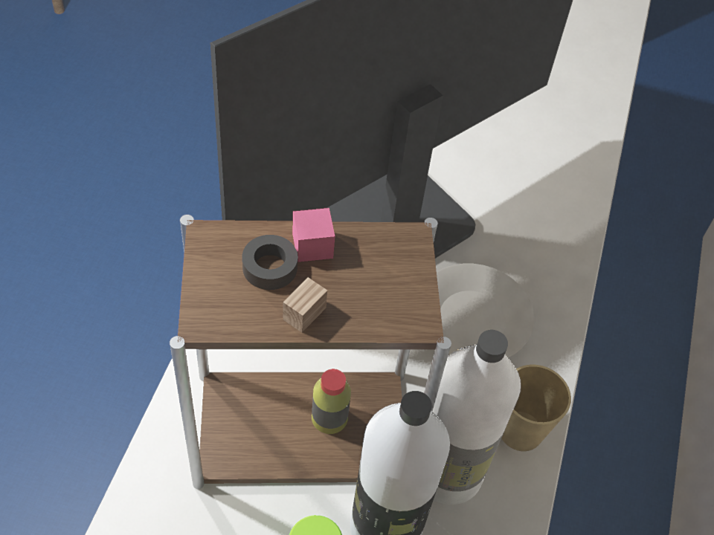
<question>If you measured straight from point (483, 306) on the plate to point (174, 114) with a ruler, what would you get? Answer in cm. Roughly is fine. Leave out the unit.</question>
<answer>139</answer>
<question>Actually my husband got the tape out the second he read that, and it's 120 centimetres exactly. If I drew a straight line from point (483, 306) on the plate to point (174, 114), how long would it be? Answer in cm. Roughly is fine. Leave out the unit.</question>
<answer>120</answer>
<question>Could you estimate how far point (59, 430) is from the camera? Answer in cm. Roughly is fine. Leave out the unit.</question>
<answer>171</answer>
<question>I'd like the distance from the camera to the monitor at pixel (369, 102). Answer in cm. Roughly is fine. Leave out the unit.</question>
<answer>103</answer>
